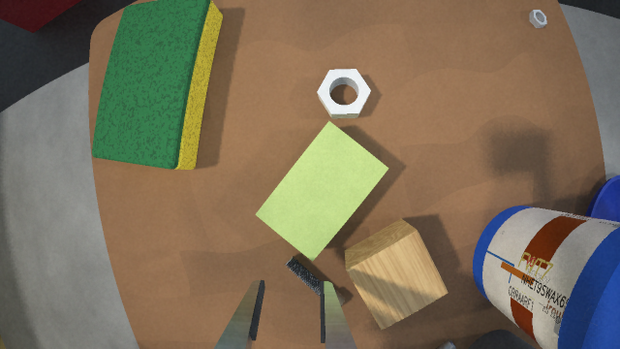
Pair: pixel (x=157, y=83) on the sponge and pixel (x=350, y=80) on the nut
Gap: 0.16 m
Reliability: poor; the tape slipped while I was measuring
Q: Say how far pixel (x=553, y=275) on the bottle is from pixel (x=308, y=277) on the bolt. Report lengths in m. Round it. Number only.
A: 0.13
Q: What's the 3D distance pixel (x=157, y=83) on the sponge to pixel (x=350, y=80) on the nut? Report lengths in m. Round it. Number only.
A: 0.11
